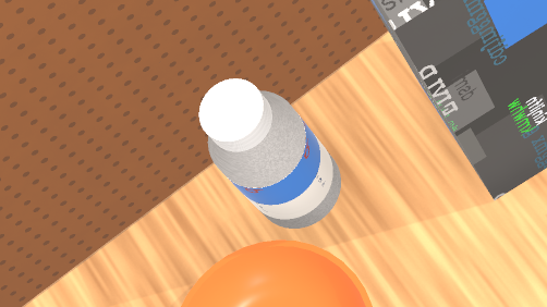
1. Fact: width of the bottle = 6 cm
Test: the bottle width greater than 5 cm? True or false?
True
